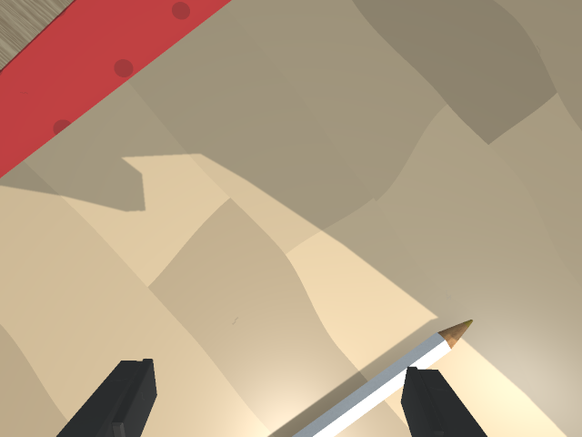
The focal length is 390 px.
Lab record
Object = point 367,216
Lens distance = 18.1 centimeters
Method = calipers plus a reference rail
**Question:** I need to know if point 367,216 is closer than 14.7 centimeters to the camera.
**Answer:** Nope.

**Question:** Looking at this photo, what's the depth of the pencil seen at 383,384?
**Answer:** 17 centimeters.

